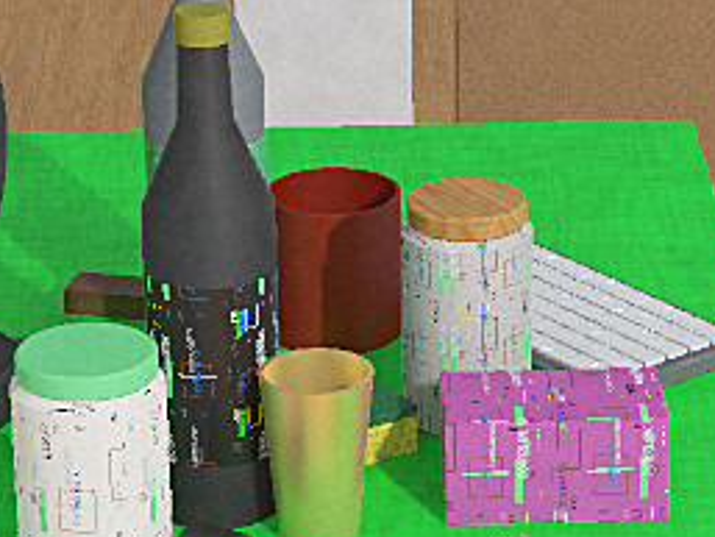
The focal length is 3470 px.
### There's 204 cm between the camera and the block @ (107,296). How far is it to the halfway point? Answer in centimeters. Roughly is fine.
102

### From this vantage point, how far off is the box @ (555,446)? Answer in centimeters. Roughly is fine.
177

